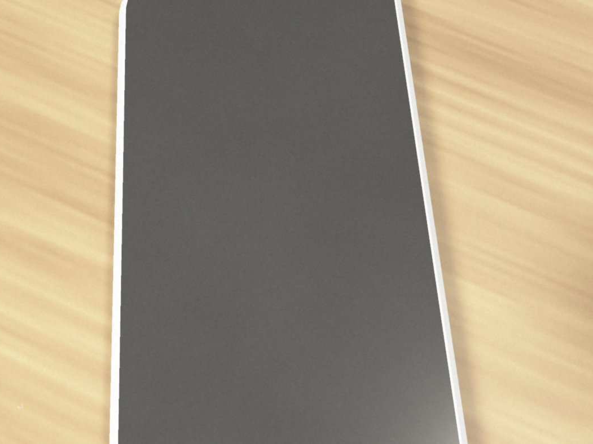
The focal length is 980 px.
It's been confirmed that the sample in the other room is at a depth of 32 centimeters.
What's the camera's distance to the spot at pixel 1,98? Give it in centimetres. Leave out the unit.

26.1

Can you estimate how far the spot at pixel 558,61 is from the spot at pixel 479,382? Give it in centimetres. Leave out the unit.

9.7

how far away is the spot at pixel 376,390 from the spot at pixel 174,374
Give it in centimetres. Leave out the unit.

4.4

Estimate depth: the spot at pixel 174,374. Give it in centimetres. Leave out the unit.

21.6

